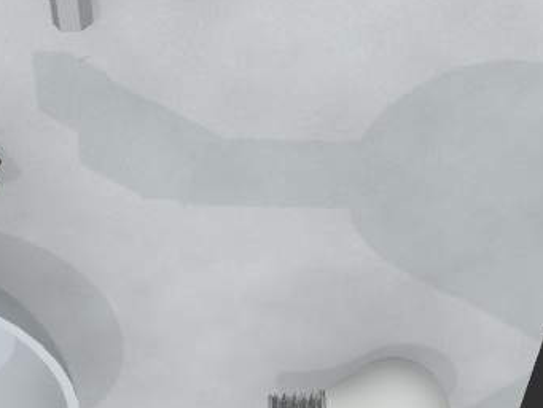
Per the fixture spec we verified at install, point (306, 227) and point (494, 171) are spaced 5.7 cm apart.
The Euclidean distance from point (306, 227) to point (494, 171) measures 5.7 cm.
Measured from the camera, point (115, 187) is 27.3 cm away.
